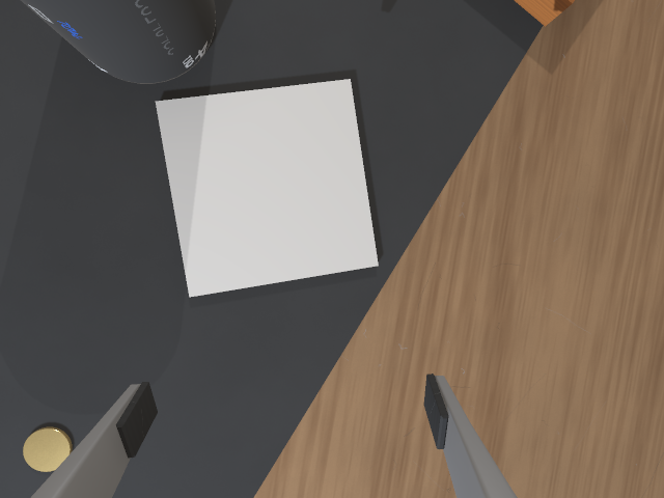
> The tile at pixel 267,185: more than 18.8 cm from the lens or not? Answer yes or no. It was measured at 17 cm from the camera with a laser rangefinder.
No.
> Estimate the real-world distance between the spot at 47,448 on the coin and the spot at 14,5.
19.1 cm.
